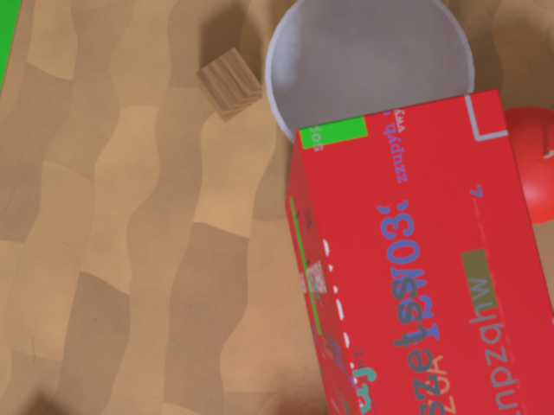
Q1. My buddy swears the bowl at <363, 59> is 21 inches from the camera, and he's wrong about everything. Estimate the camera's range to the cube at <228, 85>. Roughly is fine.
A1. 17 inches.

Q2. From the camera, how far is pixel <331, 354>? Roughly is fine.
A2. 12 inches.

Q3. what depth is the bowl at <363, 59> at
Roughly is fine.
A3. 18 inches.

